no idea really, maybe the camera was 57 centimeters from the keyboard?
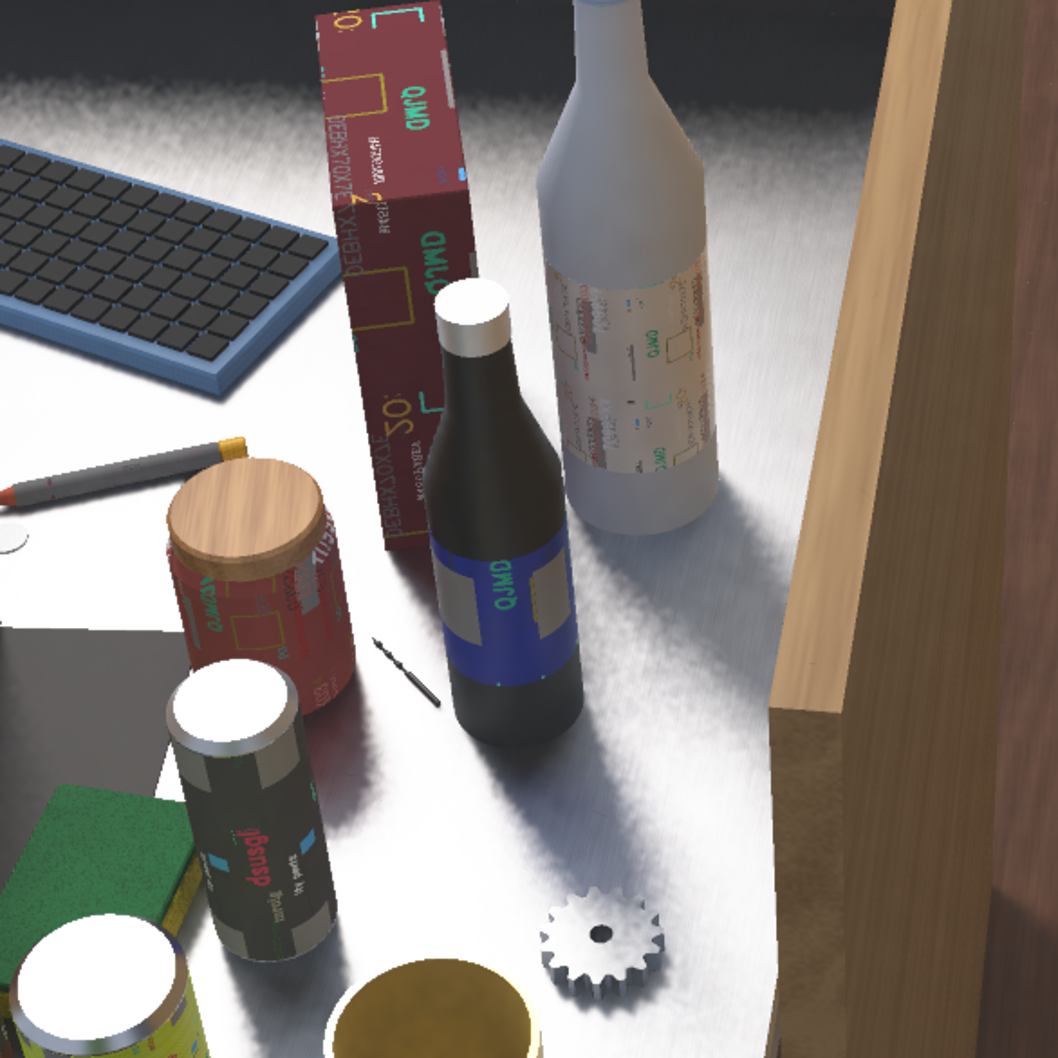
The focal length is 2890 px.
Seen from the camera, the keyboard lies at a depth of 158 centimeters.
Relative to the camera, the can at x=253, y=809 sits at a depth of 115 centimeters.
